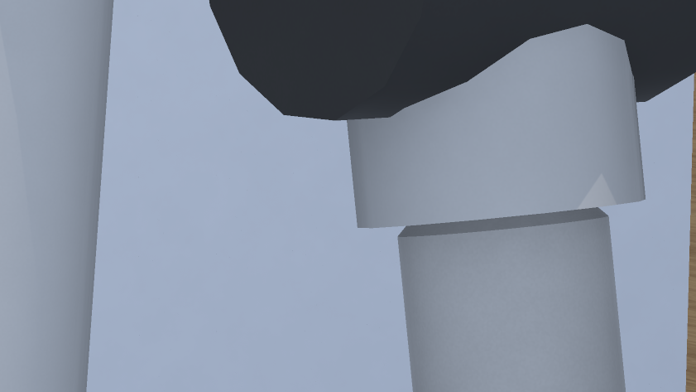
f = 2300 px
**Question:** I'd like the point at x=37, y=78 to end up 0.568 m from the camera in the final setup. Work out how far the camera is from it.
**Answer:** 0.728 m.

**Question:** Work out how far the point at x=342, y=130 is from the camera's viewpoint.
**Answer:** 2.968 m.

